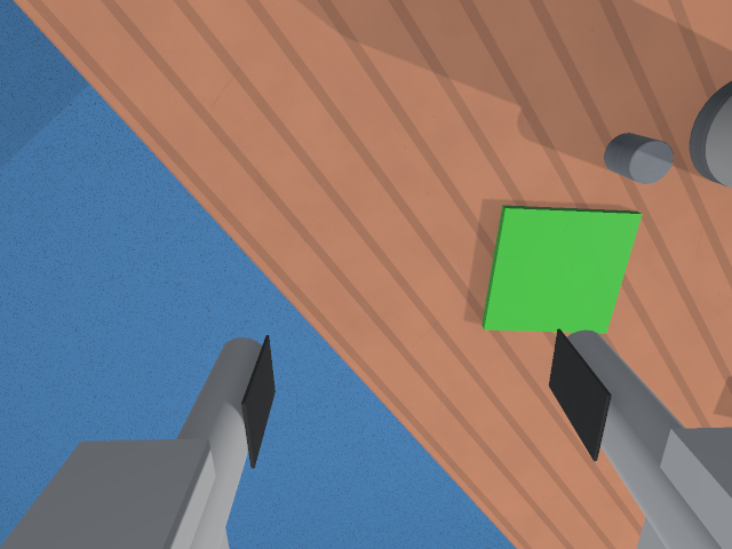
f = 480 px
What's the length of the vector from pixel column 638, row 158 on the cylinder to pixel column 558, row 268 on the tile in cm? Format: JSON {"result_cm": 8.3}
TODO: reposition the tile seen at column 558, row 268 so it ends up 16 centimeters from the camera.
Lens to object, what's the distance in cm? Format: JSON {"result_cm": 31.8}
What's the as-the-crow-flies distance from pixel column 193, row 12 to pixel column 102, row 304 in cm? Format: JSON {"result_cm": 121.2}
